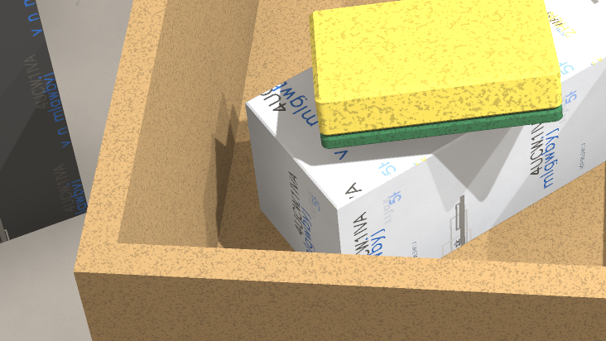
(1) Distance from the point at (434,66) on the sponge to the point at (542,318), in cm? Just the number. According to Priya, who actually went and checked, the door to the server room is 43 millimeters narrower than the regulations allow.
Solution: 15.8
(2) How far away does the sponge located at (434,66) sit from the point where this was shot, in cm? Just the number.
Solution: 79.4
